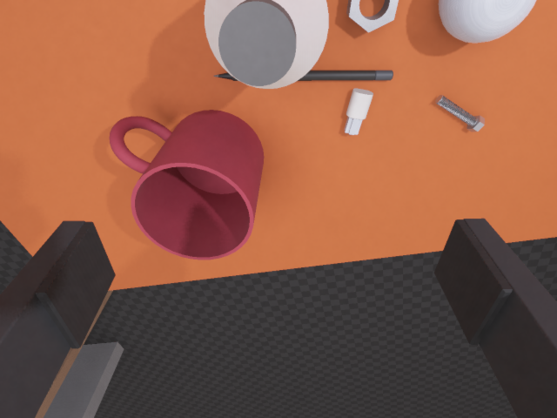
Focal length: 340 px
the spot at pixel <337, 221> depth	375mm
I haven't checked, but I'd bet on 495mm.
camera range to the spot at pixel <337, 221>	375mm
